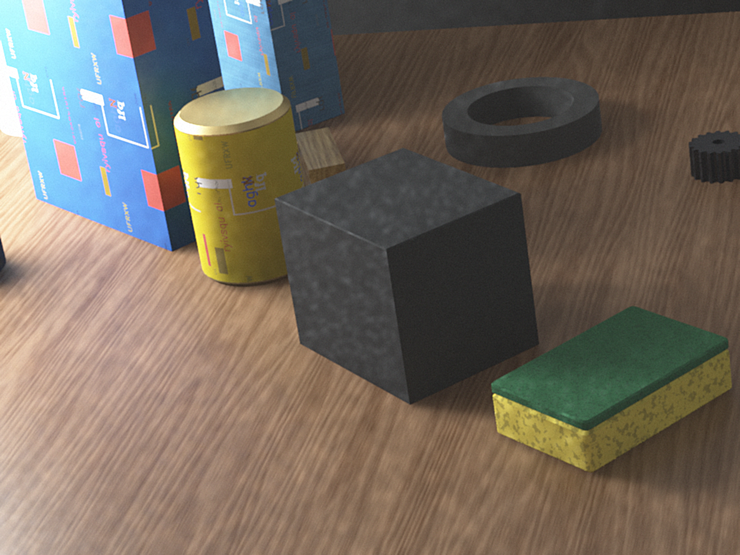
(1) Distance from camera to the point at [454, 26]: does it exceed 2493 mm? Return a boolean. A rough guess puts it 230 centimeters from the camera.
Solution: False
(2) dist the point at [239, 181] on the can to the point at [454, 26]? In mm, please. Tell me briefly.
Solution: ~825 mm
